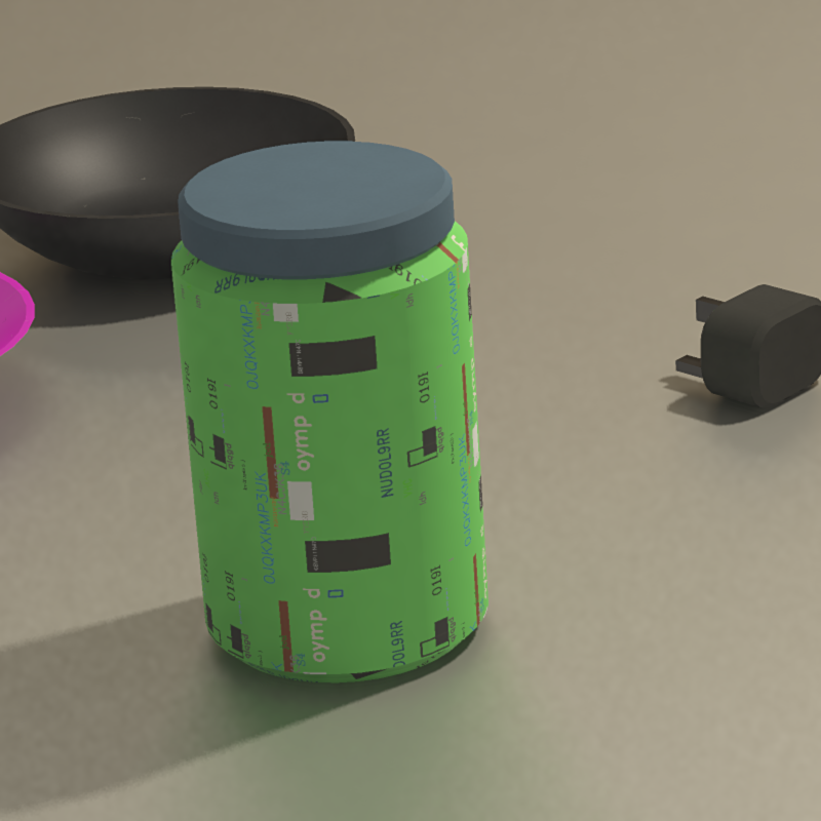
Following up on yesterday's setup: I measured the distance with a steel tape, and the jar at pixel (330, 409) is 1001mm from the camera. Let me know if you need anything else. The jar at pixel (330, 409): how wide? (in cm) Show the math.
Depth: about 100.1 cm (as stated)
Edges: (187, 420), (476, 402)
Apparent size = sqrt((476 - 187)^2 + (420 - 402)^2) = 290 px
Focal length: about 3430 px
True size = depth * apparent size / focal length = 100.1 * 290 / 3430 = 8.5 cm
